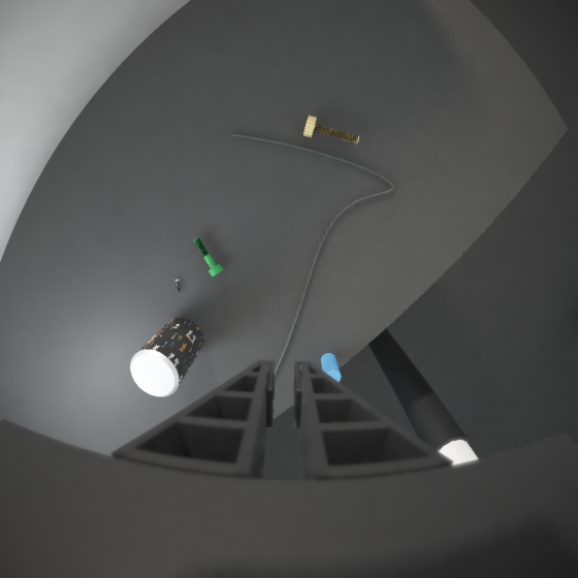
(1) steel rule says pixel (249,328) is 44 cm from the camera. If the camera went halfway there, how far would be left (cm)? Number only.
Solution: 22
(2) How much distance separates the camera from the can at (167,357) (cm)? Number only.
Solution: 32.4
